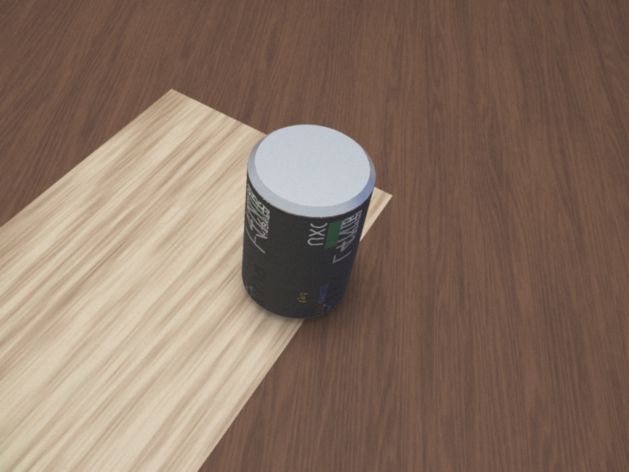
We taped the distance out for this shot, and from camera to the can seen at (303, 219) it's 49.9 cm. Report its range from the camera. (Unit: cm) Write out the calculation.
Distance from the camera ~ 49.9 cm (given)
Answer: 49.9 cm
